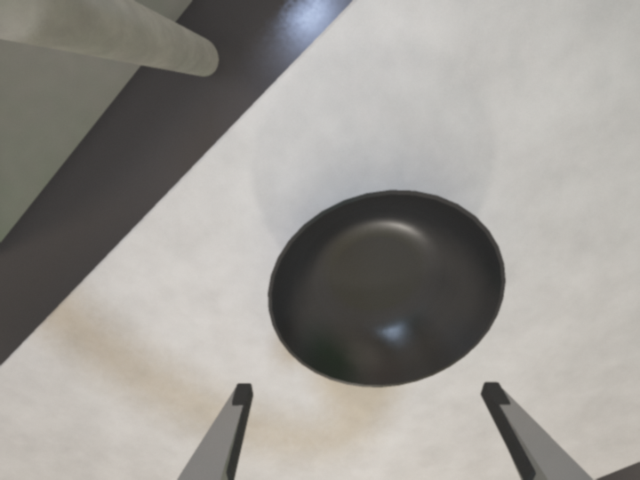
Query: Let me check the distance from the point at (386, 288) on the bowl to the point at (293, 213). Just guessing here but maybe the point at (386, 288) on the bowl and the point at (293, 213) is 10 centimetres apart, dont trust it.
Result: about 11 centimetres
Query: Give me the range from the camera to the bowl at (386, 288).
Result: about 28.5 centimetres
